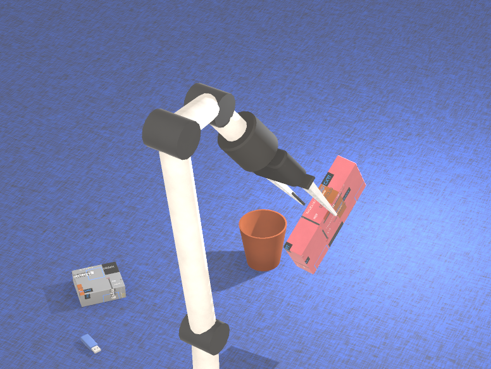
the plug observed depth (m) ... 2.25
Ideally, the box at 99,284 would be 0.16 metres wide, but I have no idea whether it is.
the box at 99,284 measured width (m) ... 0.08
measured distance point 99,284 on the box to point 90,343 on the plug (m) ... 0.14
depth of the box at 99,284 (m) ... 2.34
